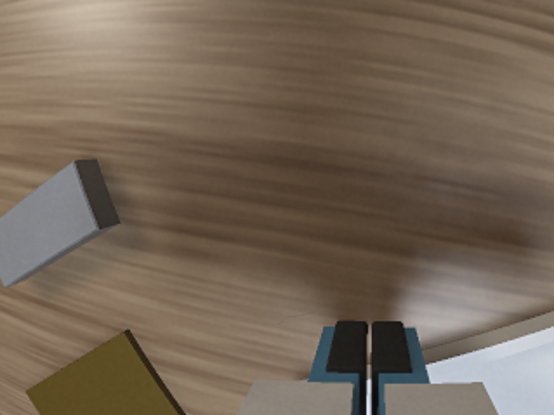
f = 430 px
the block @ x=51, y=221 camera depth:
6.1 in.
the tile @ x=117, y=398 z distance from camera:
6.8 in.
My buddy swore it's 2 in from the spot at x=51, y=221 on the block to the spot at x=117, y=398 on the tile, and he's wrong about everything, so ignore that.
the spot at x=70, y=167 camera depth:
5.9 in.
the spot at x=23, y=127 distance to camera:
6.9 in.
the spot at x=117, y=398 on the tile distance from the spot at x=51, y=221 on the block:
3.3 in.
